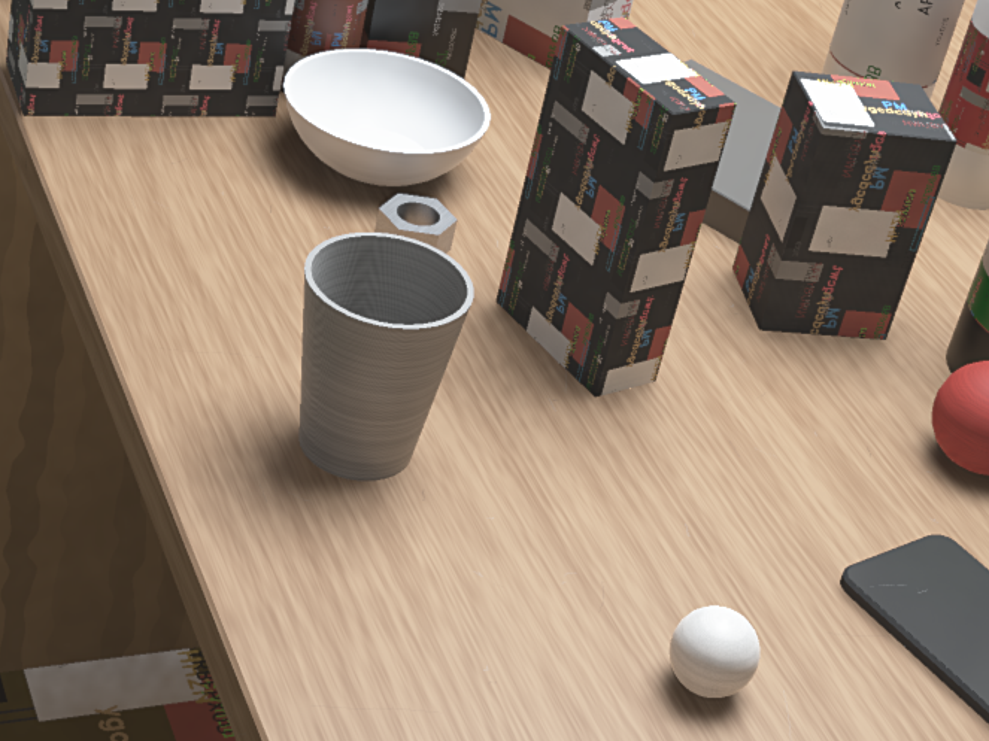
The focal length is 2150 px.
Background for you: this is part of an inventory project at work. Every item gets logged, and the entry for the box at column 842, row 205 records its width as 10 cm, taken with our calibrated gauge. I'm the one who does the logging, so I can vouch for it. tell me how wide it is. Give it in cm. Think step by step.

True size = 10.0 cm (from the question)
So the width is 10.0 cm.
